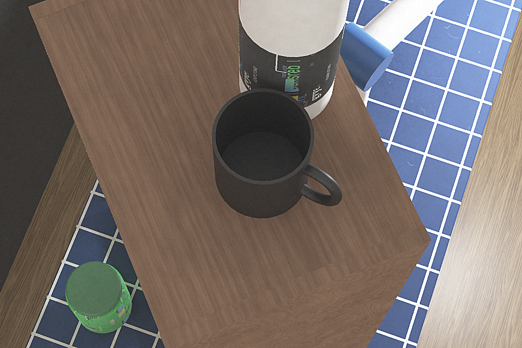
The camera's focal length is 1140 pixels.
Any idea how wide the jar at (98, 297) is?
8.1 cm
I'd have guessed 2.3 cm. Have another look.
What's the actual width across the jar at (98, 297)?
8.1 cm
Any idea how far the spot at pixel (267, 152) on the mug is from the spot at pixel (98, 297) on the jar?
59.6 cm
